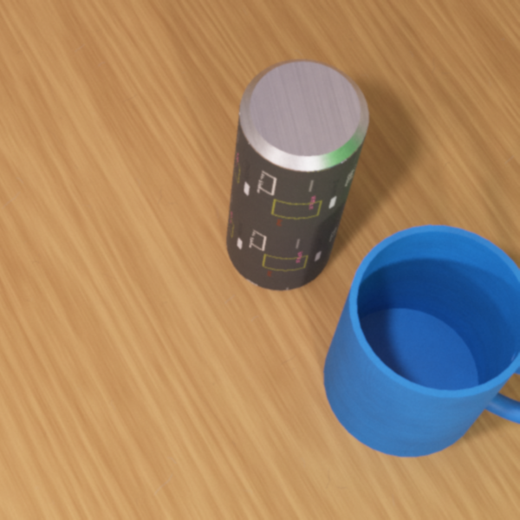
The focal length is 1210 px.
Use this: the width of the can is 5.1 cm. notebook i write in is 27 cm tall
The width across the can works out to 5.1 cm.
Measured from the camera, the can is 48.6 cm away.
